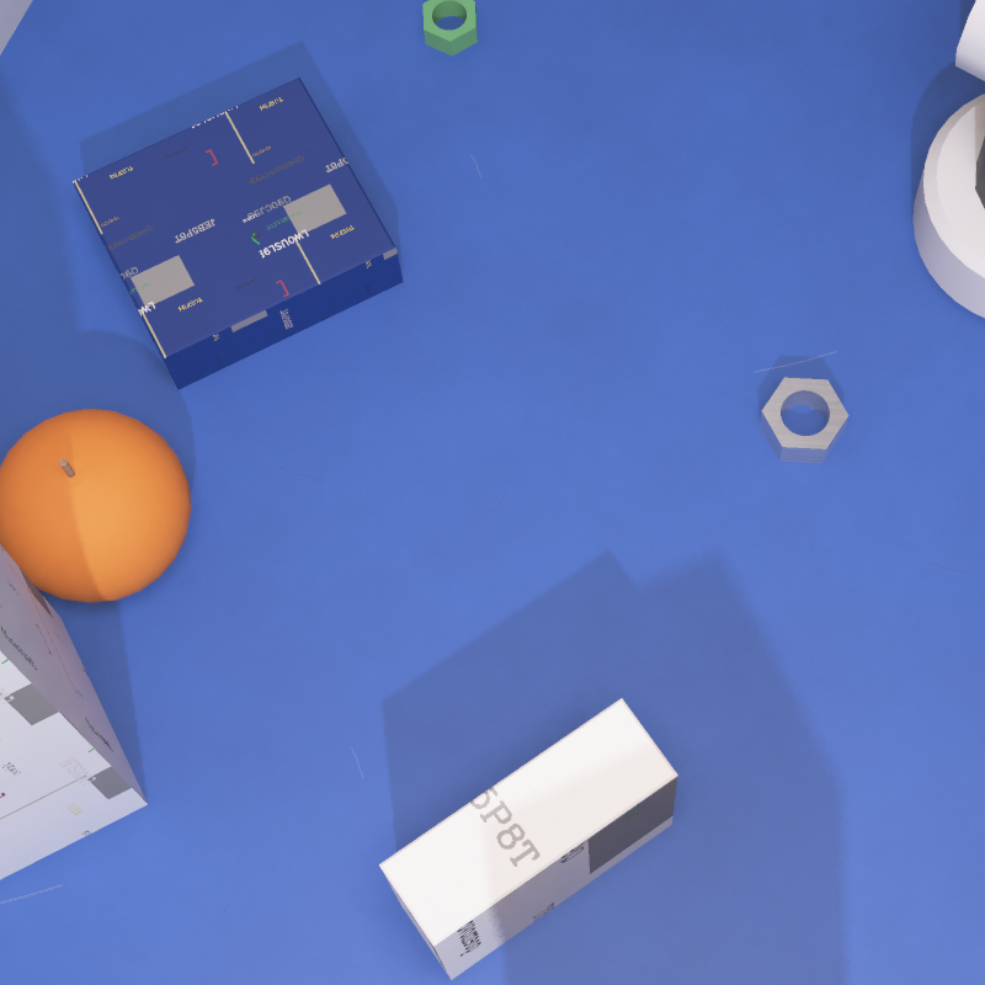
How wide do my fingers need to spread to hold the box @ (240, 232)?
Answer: Something like 87 millimeters.
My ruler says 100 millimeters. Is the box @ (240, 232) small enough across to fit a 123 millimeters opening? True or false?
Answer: true
